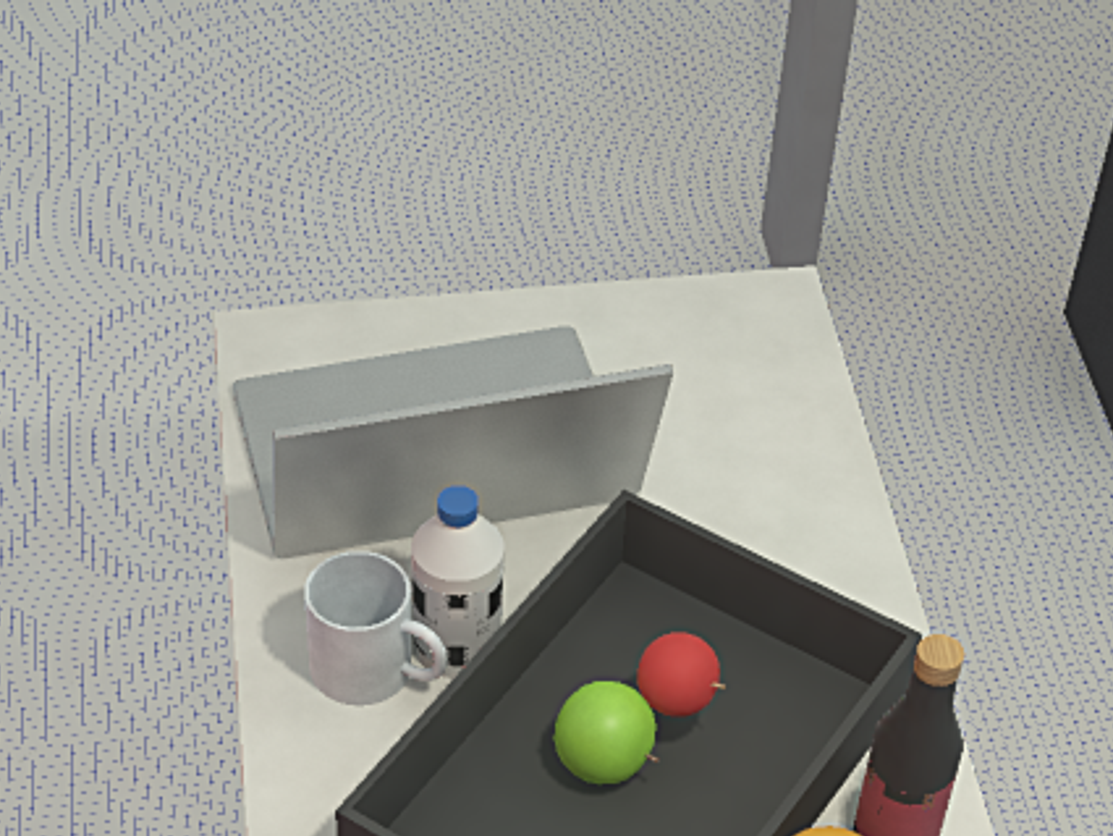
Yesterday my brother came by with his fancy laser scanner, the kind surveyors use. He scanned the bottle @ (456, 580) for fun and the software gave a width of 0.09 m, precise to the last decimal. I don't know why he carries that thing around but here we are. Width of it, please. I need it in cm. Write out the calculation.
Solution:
True size = 9.0 cm, as given
No estimate is needed, so the answer is 9.0 cm.
